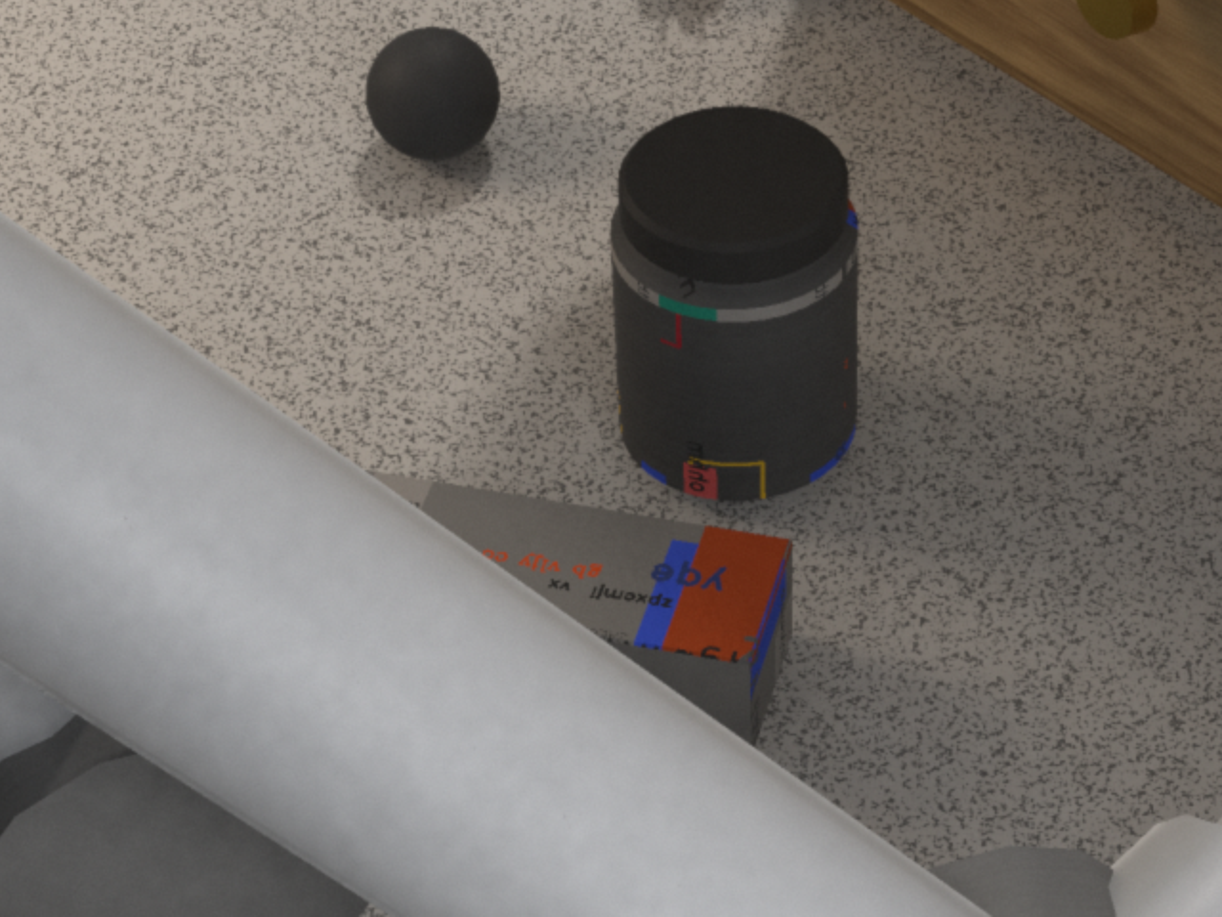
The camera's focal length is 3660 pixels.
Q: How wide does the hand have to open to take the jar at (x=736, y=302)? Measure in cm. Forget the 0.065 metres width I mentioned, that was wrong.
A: 6.8 cm
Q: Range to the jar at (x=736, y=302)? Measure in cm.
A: 100.1 cm
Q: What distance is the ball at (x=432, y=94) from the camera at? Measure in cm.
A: 114.6 cm
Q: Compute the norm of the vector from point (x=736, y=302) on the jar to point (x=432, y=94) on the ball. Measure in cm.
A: 18.6 cm
